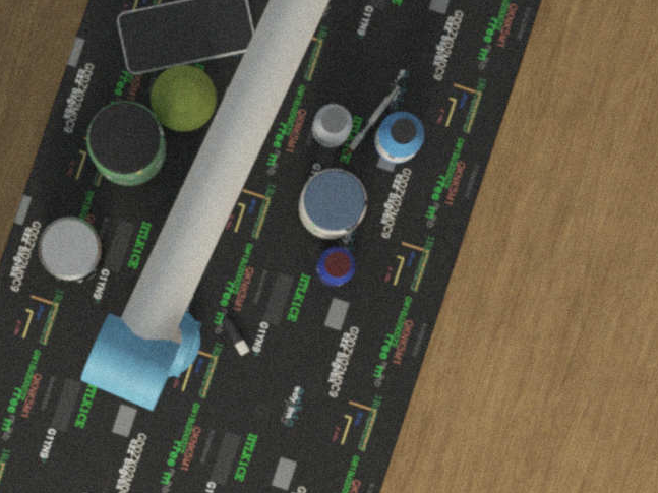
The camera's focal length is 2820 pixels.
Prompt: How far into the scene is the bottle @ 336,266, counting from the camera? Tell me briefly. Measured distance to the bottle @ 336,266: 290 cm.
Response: The stated value is 290 cm.

